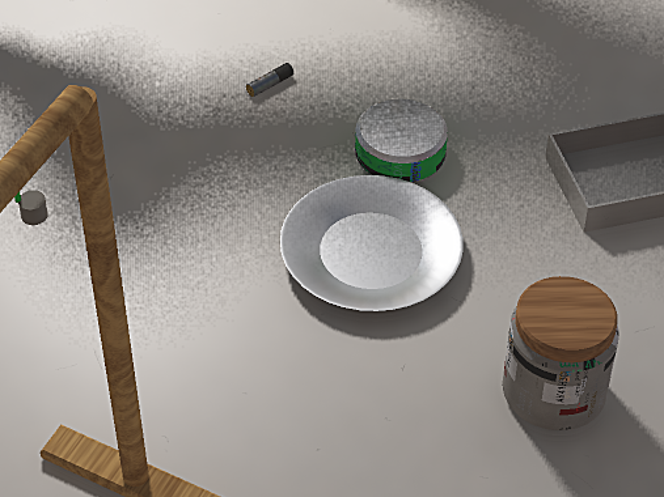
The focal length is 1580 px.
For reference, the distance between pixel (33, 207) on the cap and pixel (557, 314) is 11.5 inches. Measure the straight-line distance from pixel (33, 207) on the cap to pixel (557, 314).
11.5 inches.
